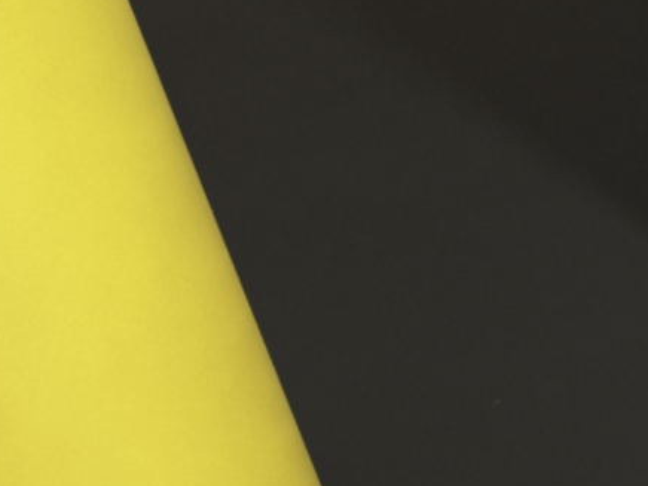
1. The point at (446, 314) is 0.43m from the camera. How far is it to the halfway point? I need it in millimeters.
215 millimeters.
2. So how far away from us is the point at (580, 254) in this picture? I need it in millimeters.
433 millimeters.
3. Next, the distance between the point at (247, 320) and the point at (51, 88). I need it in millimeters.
61 millimeters.
